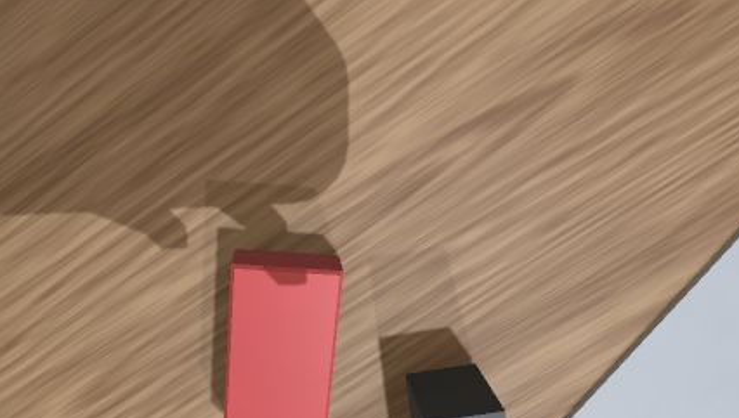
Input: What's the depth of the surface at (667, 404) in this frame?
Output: Approx. 245 millimetres
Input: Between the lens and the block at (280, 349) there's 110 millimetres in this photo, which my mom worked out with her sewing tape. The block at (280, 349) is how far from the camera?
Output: 110 millimetres
